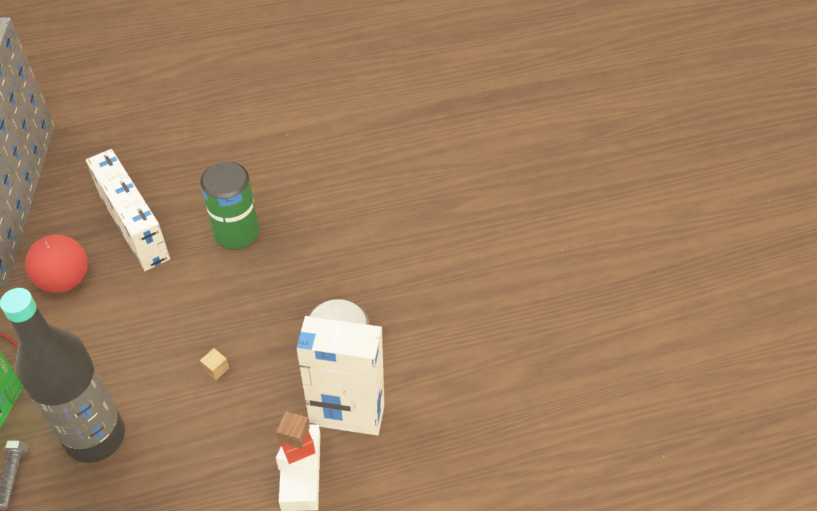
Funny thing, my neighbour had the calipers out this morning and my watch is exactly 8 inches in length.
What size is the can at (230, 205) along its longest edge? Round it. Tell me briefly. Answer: My estimate is 5 inches.
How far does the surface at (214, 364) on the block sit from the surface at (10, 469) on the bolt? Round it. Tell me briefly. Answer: Close to 11 inches.
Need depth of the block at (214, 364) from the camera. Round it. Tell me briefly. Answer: Roughly 48 inches from the viewpoint.
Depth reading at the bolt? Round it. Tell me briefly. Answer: 45 inches from the camera.
